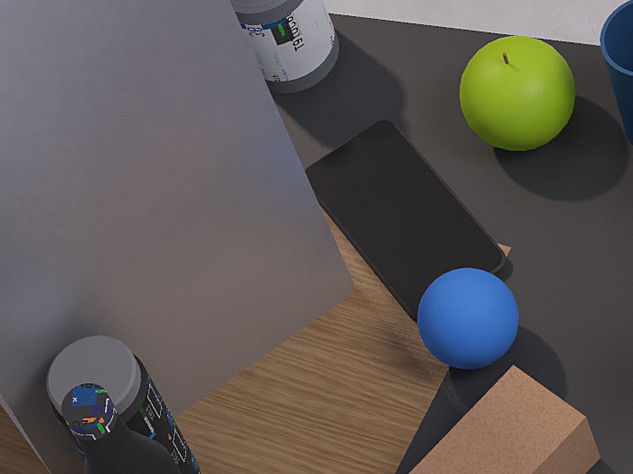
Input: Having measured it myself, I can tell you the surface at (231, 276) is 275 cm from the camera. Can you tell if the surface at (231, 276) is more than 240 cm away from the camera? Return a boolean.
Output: true
